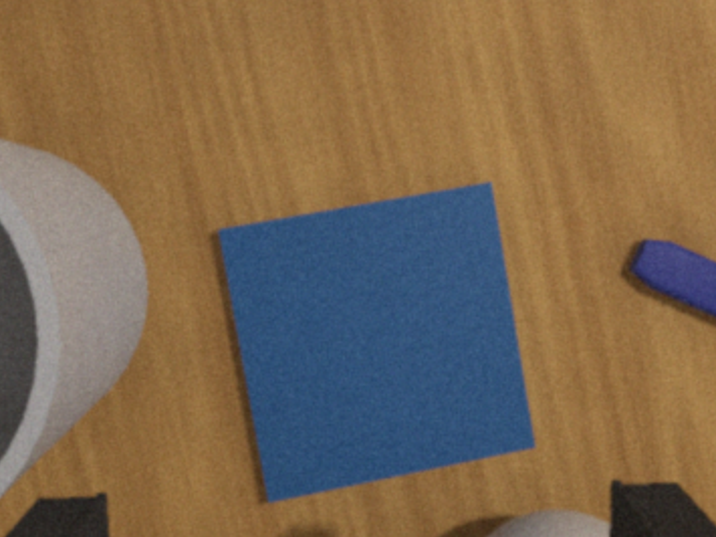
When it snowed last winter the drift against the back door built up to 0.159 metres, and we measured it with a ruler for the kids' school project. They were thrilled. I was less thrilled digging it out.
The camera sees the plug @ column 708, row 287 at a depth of 0.211 metres.
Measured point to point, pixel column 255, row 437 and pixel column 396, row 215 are 0.063 metres apart.
